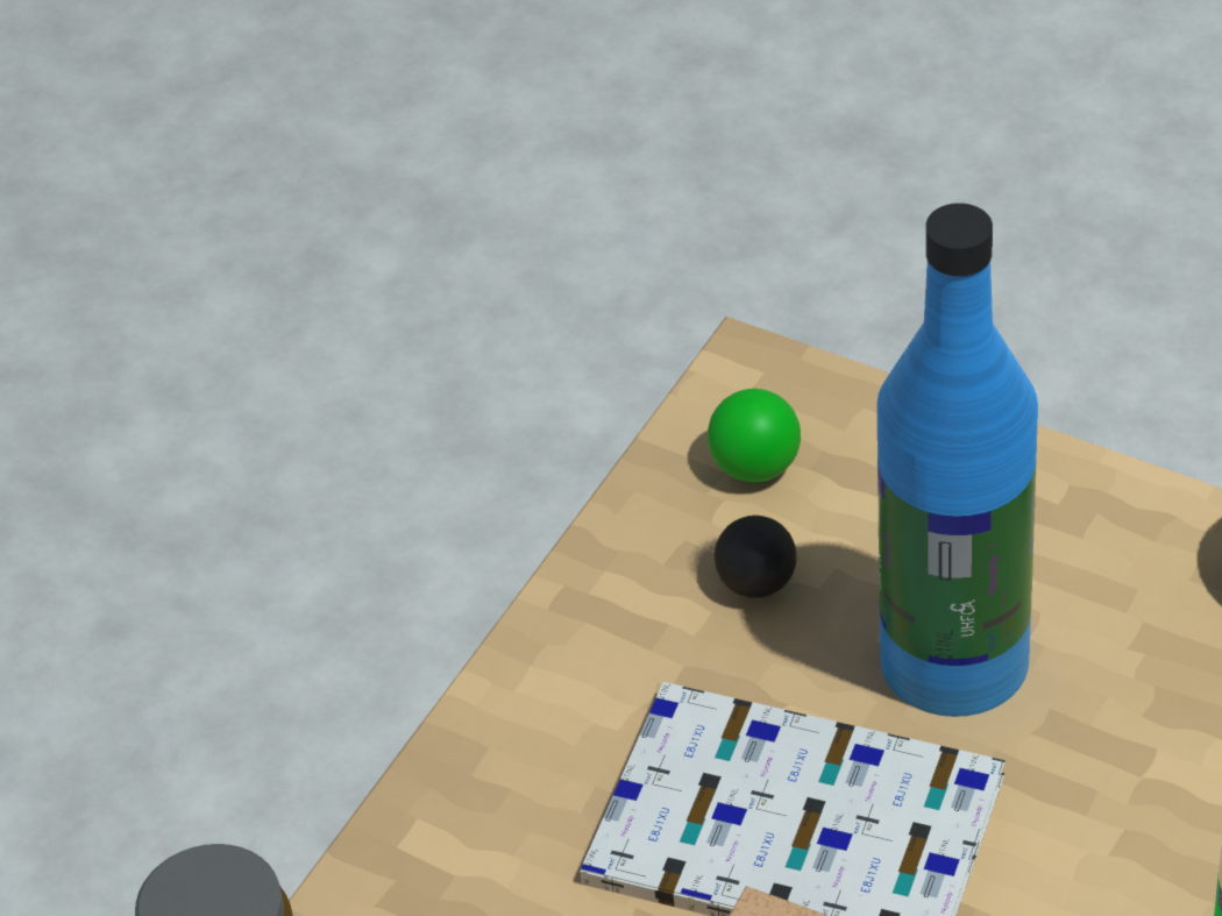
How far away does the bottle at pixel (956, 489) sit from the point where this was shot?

1.62 m

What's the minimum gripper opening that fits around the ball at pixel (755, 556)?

0.04 m

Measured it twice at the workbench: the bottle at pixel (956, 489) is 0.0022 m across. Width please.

0.0022 m can't be right. It looks like about 0.07 m.

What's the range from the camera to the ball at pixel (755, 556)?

1.77 m

